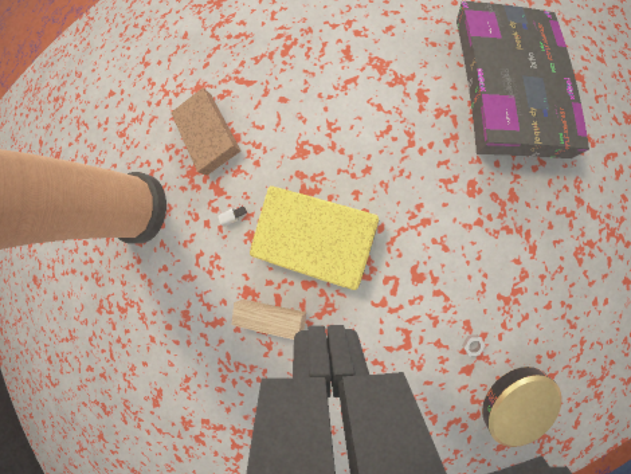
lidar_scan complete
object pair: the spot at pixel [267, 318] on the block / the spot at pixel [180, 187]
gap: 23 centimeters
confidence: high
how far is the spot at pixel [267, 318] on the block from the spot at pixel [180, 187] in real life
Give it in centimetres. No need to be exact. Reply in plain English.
Straight-line distance, the spot at pixel [267, 318] on the block to the spot at pixel [180, 187]: 23 centimeters.
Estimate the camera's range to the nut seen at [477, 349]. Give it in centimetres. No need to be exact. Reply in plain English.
In camera coordinates, the nut seen at [477, 349] has a depth of 37 centimeters.
